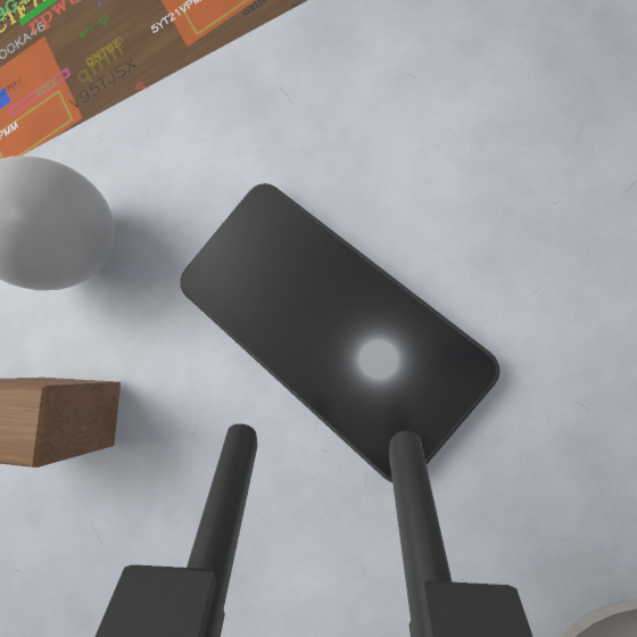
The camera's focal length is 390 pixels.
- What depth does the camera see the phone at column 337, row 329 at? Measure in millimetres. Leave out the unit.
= 192
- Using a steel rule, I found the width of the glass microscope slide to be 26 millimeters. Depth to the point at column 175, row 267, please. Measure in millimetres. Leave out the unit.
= 222
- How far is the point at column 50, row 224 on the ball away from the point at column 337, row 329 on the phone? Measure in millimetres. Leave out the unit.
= 140
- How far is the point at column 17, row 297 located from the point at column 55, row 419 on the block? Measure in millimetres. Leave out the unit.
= 108
